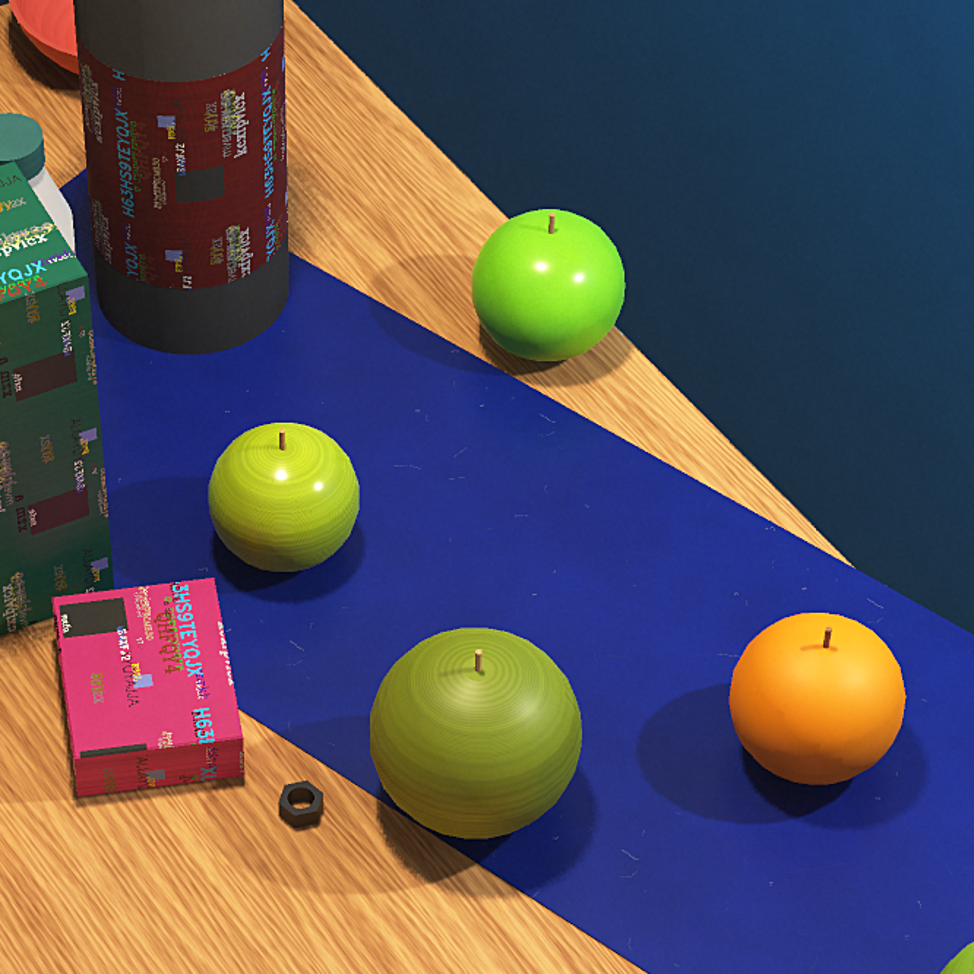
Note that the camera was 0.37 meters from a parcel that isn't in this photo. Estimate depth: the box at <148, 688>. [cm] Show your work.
Real size ≈ 6.7 cm
Edge pixels: (65, 697), (231, 675)
Size in pixels = √((231 - 65)² + (697 - 675)²) = 167 px
Focal length ≈ 3230 px
Depth = focal length × real size / size in pixels = 3230 × 6.7 / 167 = 129.6 cm
